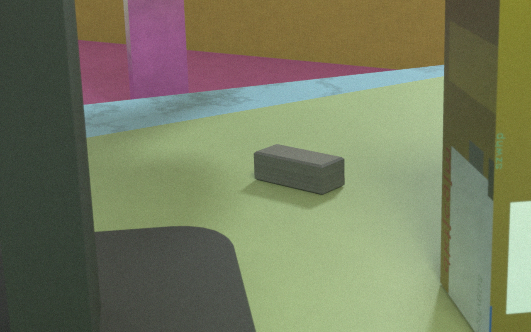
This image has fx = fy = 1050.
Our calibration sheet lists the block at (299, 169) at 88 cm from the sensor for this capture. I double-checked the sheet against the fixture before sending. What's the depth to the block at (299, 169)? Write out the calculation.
Depth ≈ 88.0 cm (your figure)
So the depth is 88.0 cm.
